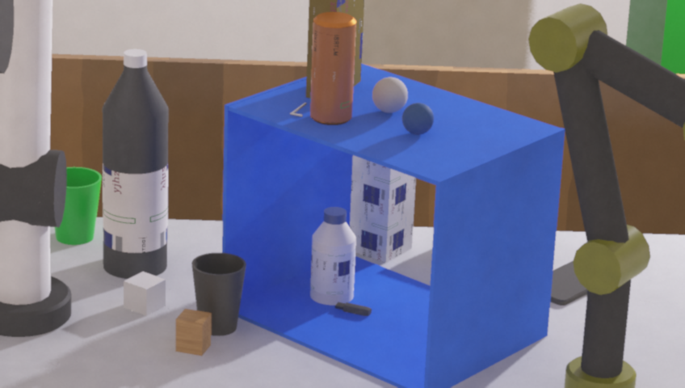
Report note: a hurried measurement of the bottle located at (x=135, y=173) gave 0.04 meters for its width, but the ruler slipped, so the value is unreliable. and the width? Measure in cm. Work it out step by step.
Distance ≈ 286.9 cm
Opposite edges: (102, 164), (167, 164)
Span in pixels = 167 − 102 = 65 px
Focal length ≈ 2140 px
Physical span = distance × span in pixels ÷ focal length = 286.9 × 65 ÷ 2140 = 8.7 cm
